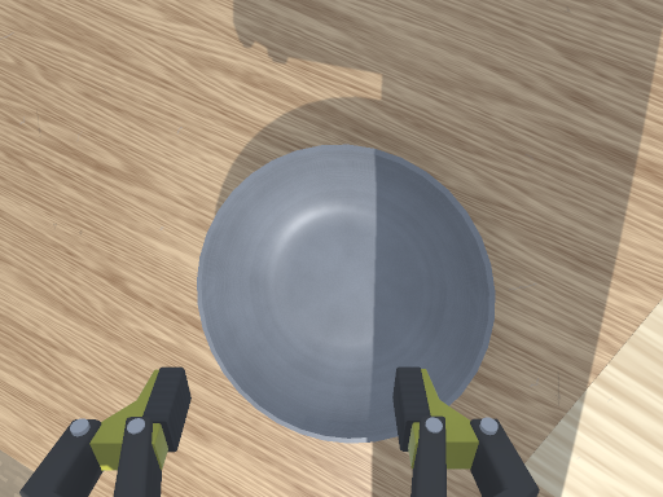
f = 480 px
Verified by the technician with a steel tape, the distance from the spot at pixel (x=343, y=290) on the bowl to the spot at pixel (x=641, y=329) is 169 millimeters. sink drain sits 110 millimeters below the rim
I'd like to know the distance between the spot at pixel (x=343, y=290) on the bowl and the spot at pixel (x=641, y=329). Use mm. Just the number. 169
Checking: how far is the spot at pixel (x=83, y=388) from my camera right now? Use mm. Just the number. 359
